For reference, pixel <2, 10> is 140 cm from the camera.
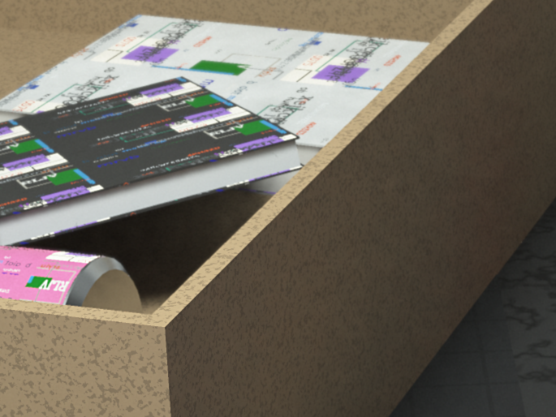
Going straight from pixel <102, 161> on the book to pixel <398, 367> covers 16.6 cm.
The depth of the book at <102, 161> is 104.9 cm.
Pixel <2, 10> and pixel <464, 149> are 45.5 cm apart.
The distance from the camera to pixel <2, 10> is 140 cm.
